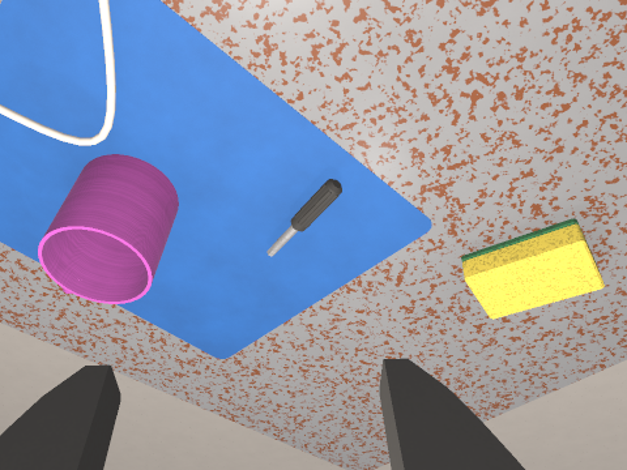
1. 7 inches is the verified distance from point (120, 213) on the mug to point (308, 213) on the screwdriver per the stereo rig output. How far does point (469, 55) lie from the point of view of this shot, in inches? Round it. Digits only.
18
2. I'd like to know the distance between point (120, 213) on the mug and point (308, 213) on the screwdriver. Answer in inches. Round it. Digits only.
7
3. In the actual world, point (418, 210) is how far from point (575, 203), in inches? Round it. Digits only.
6
